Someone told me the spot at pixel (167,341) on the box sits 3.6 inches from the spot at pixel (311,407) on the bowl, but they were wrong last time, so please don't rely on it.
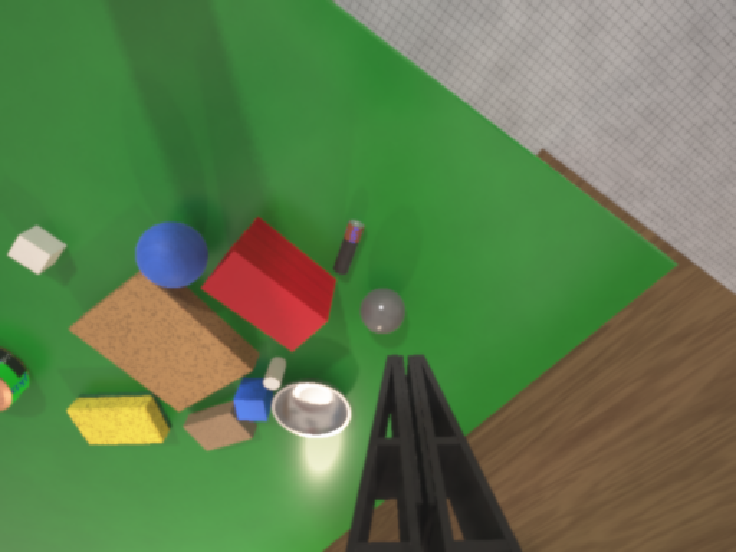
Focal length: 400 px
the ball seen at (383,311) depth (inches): 14.1
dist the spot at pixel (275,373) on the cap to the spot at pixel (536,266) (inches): 11.1
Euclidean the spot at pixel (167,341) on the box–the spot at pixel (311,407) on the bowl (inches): 7
